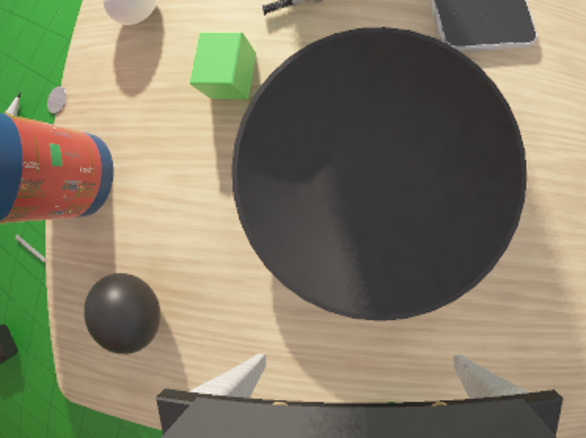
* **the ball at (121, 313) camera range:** 206 mm
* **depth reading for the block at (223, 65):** 202 mm
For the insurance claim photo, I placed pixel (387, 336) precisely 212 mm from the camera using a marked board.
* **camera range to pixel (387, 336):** 212 mm
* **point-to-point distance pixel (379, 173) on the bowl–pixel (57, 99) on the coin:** 230 mm
